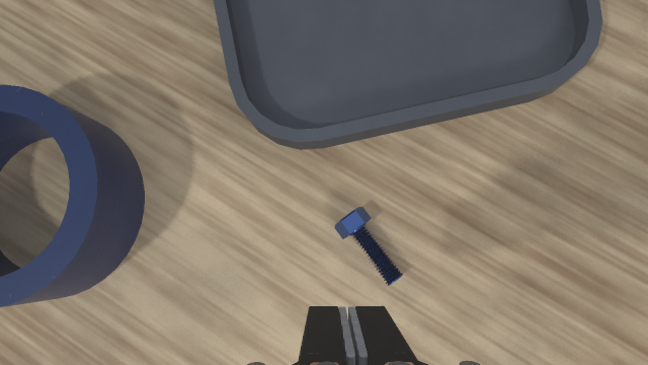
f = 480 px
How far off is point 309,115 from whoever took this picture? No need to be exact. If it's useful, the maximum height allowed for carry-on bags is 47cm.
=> Depth: 26cm.
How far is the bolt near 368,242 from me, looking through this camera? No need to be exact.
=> The camera is 24cm from the bolt near 368,242.
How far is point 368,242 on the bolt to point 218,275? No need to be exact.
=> That's roughly 8cm.
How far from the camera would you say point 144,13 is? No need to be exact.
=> It's roughly 27cm from the lens.
